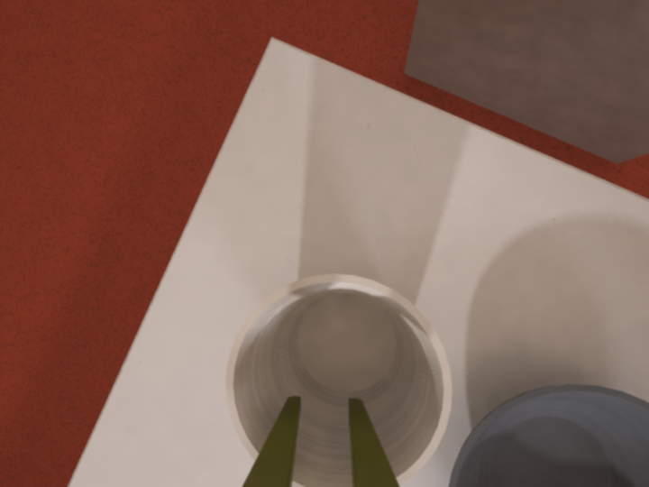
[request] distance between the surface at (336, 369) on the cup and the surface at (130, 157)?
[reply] 115.2 centimeters
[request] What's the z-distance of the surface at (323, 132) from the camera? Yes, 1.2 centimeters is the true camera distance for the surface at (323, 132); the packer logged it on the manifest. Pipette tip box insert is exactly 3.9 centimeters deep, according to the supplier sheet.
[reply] 1.2 centimeters can't be right. It looks like about 23.8 centimeters.
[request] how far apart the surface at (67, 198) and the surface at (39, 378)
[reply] 51.8 centimeters
